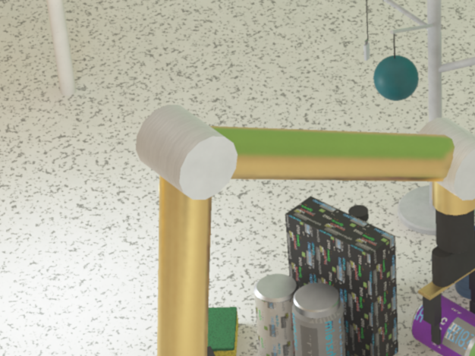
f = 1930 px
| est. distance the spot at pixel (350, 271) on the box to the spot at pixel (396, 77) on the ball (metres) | 0.29 |
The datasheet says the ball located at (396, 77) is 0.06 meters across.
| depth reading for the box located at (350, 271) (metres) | 2.53 |
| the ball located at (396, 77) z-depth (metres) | 2.58 |
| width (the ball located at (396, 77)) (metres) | 0.06 |
